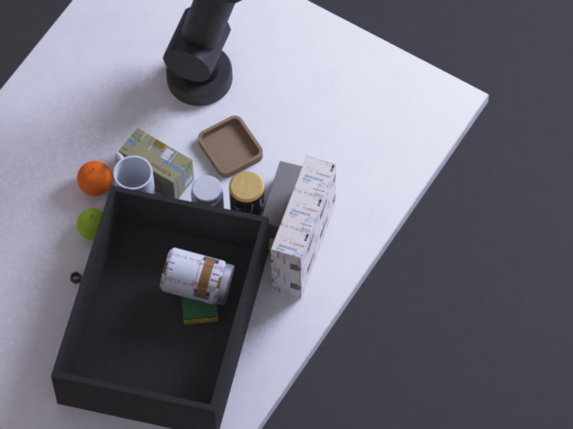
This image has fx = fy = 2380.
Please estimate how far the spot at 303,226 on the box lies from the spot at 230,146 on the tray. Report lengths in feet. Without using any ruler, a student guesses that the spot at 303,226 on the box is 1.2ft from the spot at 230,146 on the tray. 1.1
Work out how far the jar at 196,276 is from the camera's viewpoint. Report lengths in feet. 14.2
